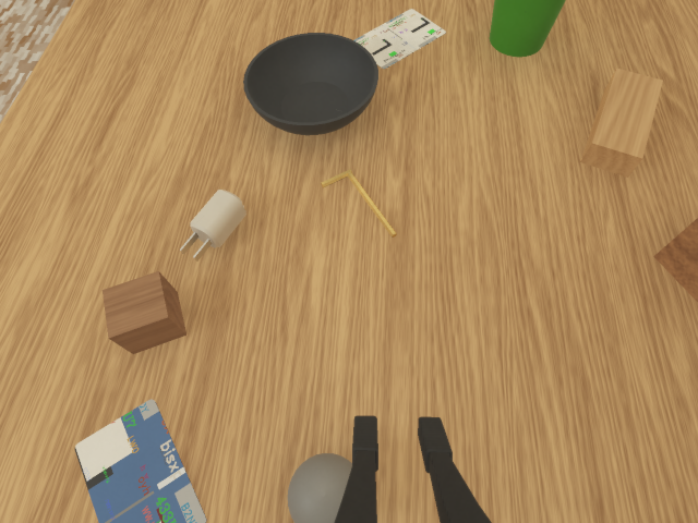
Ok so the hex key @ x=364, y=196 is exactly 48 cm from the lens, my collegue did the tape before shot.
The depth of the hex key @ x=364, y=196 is 48 cm.
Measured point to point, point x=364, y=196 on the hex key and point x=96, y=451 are 34 cm apart.
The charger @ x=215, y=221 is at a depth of 44 cm.
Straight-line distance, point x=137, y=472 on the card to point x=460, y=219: 37 cm.
